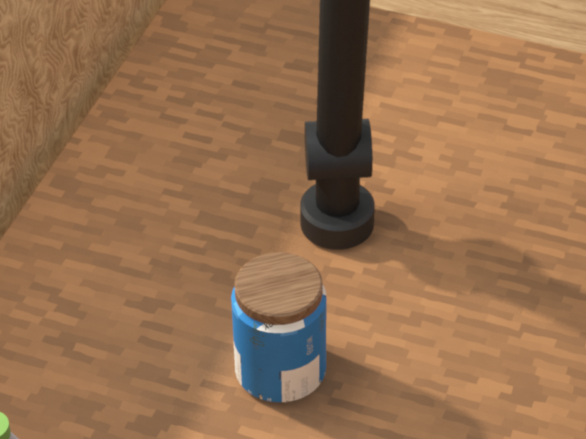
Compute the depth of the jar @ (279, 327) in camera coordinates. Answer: 4.9 ft
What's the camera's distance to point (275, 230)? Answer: 5.7 ft
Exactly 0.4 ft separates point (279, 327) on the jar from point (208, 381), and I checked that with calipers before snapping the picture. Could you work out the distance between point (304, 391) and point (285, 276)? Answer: 0.4 ft
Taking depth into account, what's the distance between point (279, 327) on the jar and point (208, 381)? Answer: 0.4 ft
